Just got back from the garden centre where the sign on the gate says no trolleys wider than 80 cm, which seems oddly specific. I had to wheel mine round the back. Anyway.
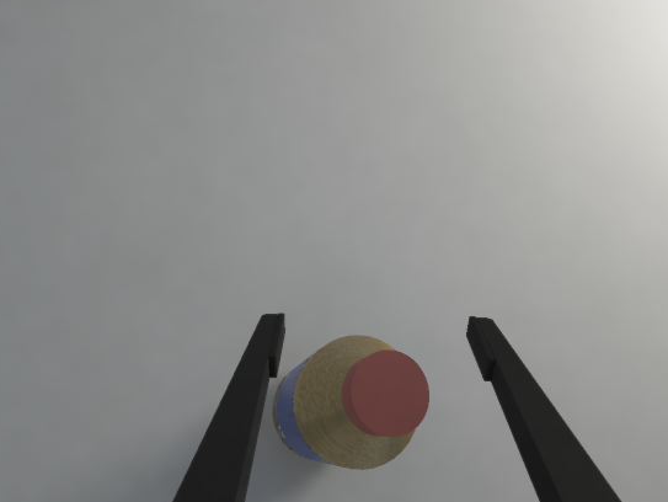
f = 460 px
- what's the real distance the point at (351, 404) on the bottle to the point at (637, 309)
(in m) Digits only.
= 0.308
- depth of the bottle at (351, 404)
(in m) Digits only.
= 0.162
